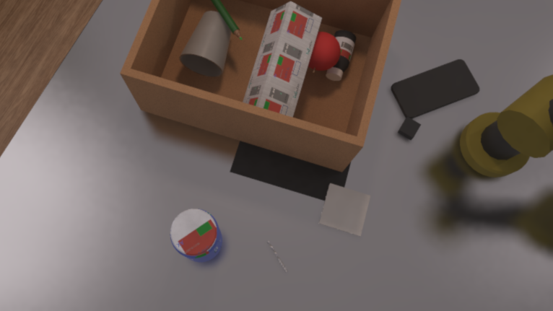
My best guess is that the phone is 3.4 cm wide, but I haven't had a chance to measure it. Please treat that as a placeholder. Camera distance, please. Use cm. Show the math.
Real size ≈ 7.7 cm
Opposite edges: (428, 70), (442, 107)
Apparent size = √((442 − 428)² + (107 − 70)²) = 40 px
Focal length ≈ 490 px
Distance = focal length × real size ÷ apparent size = 490 × 7.7 ÷ 40 = 94.3 cm
